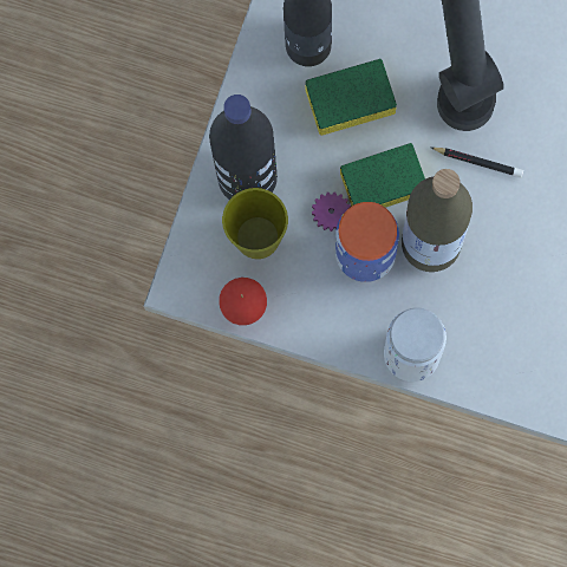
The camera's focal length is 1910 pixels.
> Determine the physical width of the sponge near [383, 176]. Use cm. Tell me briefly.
Approximately 7 centimetres.
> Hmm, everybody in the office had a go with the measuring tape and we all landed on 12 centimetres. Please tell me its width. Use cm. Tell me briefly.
12 centimetres
